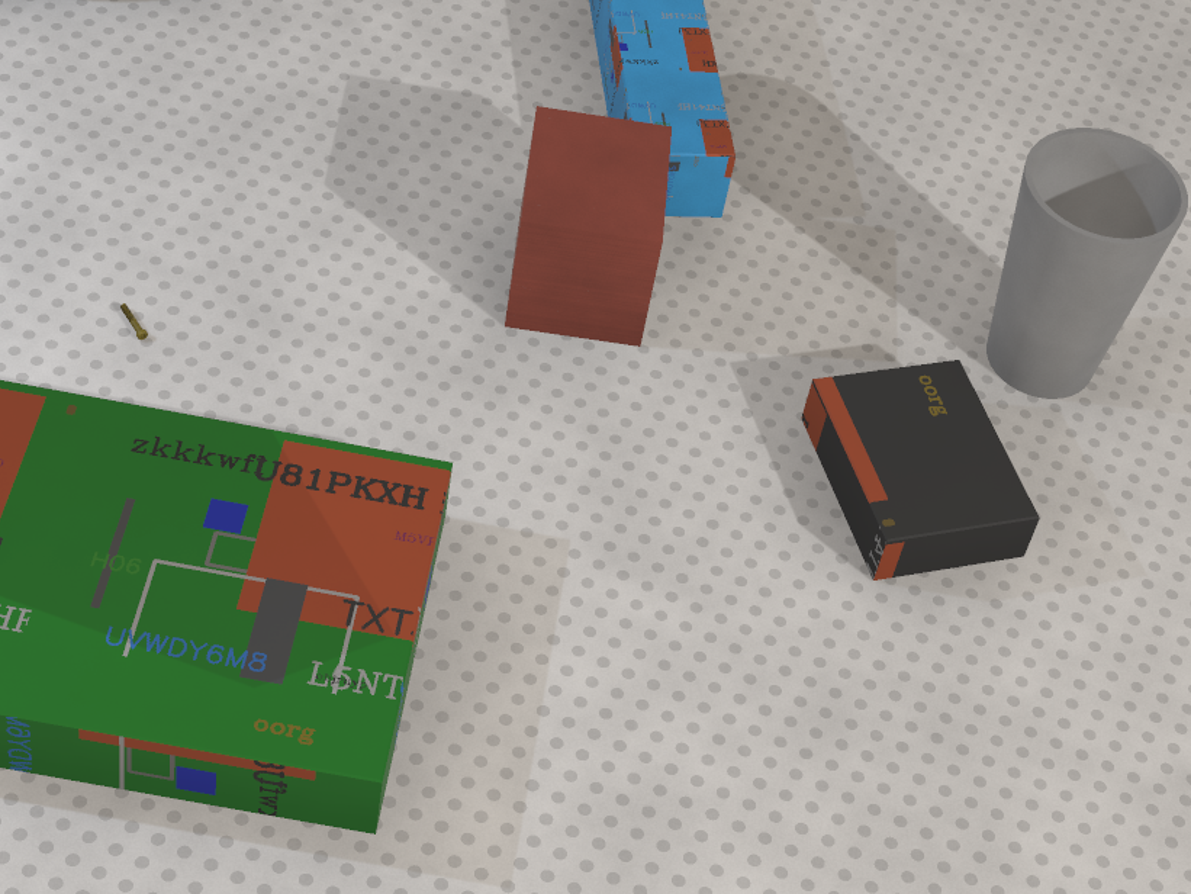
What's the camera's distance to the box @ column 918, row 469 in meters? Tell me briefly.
Roughly 1.044 metres.

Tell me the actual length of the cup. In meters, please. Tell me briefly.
close to 0.12 metres

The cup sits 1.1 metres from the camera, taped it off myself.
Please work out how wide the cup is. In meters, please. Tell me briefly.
0.065 metres

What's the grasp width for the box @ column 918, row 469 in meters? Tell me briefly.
0.077 metres

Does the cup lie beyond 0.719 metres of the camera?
Yes.

